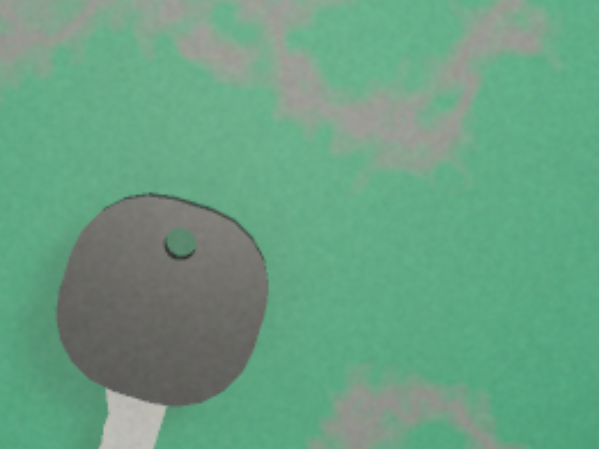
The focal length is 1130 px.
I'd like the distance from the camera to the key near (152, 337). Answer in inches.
In camera coordinates, the key near (152, 337) has a depth of 5.5 in.
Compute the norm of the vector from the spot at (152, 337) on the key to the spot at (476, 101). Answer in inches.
Straight-line distance, the spot at (152, 337) on the key to the spot at (476, 101): 2 in.
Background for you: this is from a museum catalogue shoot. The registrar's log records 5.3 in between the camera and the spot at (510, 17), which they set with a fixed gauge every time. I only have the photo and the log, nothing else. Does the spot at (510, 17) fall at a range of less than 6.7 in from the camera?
Yes.
